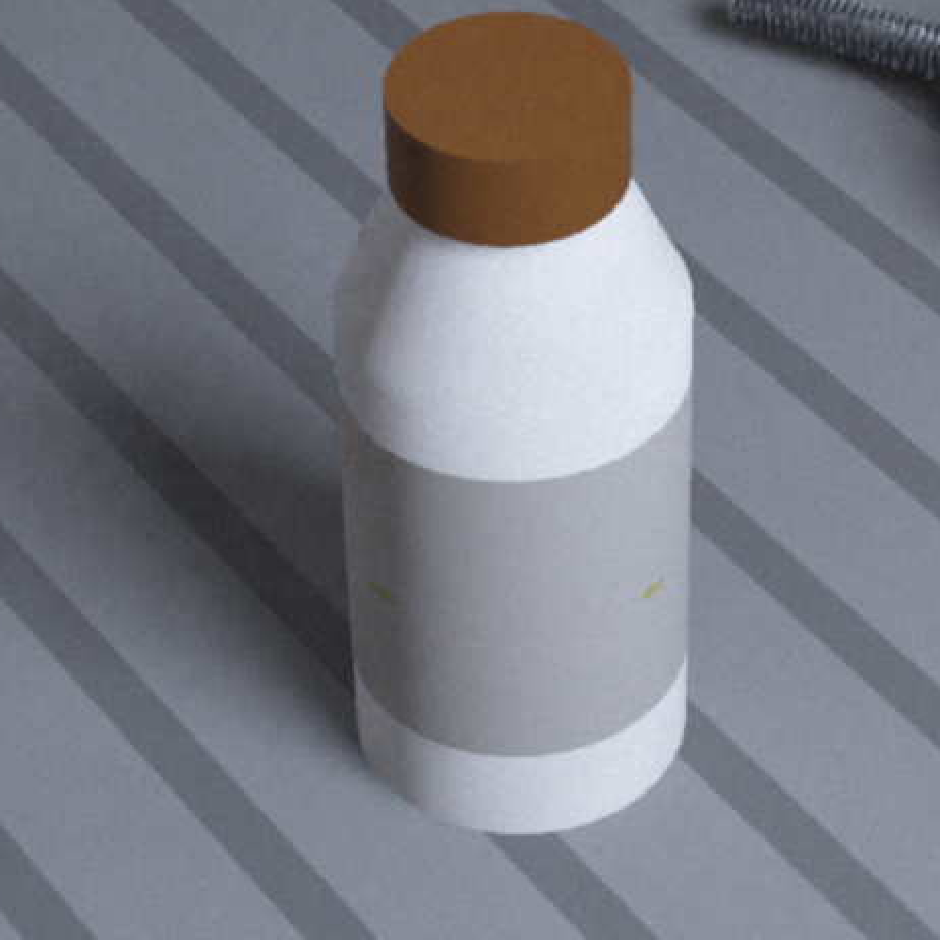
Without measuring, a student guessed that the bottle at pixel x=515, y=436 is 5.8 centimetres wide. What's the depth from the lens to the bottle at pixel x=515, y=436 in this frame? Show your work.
Real size ≈ 4.4 cm
Edges: (338, 423), (690, 423)
Size in pixels = 690 - 338 = 352 px
Focal length ≈ 3920 px
Depth = focal length * real size / size in pixels = 3920 * 4.4 / 352 = 49.0 cm
